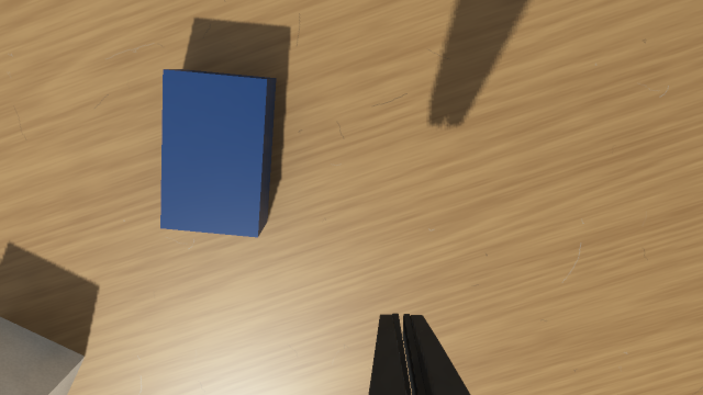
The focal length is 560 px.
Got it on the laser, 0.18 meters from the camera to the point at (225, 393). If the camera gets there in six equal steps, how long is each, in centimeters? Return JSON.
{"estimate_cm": 3}
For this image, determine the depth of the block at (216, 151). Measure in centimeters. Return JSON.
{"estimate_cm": 14.6}
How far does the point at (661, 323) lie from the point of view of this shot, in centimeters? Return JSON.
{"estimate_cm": 17.2}
